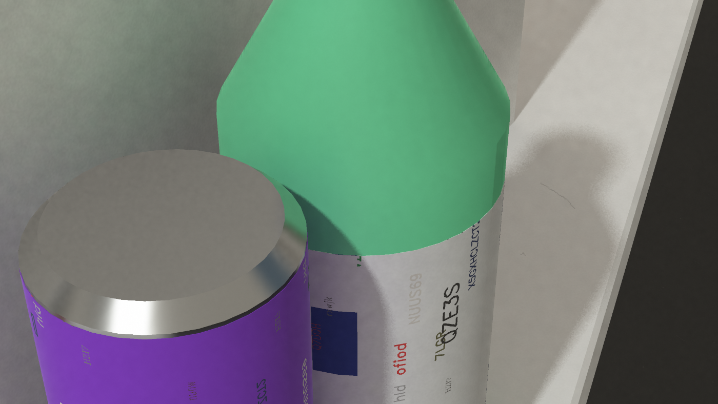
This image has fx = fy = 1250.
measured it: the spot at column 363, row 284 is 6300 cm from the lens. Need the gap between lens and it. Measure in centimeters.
Roughly 26.9 cm. The 6300 cm figure must have the wrong number or unit.
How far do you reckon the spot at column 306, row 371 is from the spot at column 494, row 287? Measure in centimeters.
roughly 7.3 cm
